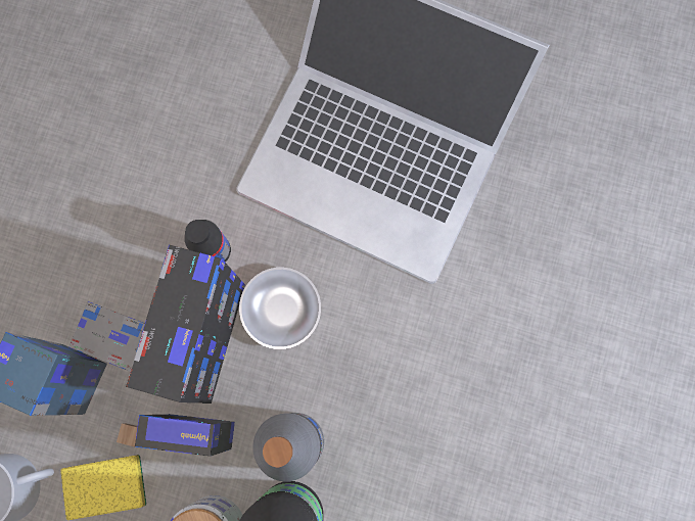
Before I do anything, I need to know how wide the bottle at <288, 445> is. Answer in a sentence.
Measured across, the bottle at <288, 445> comes to 0.081 meters.

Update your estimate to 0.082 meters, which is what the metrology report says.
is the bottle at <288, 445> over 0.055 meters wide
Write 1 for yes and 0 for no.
1

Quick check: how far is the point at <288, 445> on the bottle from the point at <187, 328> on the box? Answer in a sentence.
Taking depth into account, the point at <288, 445> on the bottle and the point at <187, 328> on the box are 0.192 meters apart.

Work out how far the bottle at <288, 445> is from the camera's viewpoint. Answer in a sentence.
Relative to the camera, the bottle at <288, 445> sits at a depth of 0.935 meters.

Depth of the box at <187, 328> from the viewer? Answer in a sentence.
The range from the camera to the box at <187, 328> is 1.043 meters.

